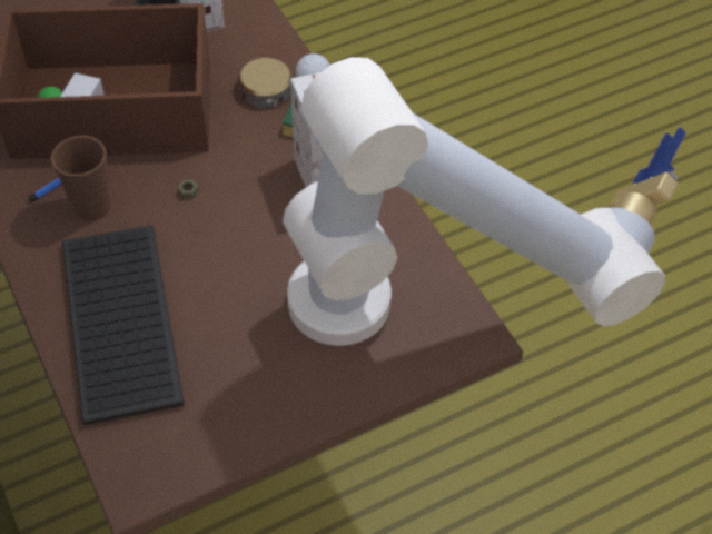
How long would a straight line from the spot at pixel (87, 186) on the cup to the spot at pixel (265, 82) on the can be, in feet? About 1.2 ft
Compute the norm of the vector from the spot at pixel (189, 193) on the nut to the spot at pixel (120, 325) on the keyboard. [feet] About 0.8 ft
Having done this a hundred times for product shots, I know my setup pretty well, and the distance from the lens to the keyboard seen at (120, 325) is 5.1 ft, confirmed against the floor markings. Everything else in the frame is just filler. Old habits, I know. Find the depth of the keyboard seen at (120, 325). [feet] 5.1 ft
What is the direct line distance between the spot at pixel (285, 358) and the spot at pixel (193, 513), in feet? About 2.7 ft
